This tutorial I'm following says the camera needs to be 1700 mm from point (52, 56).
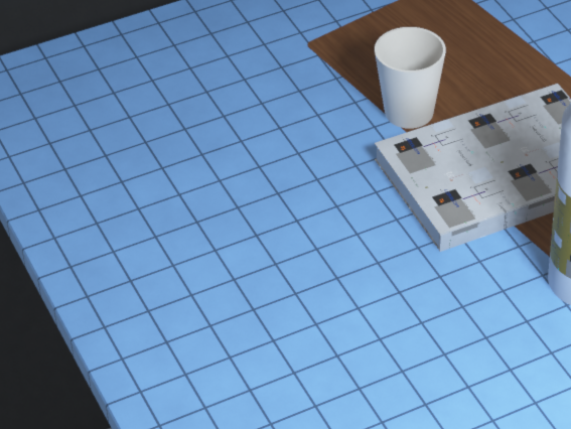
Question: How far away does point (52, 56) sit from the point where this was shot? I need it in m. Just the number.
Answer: 2.36

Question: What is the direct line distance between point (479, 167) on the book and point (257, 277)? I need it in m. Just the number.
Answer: 0.29

